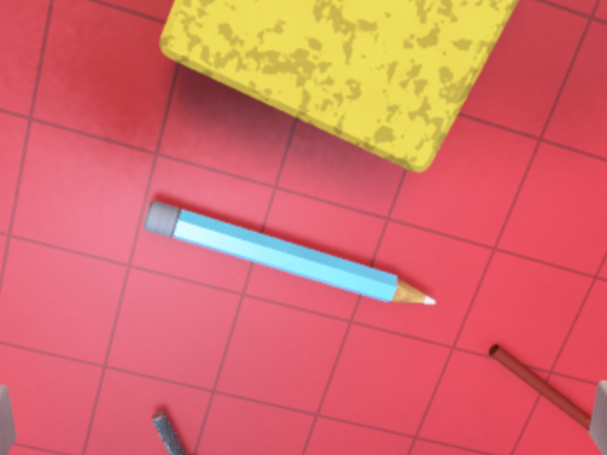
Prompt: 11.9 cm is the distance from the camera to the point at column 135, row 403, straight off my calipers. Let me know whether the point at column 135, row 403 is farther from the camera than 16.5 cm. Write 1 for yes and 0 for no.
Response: 0

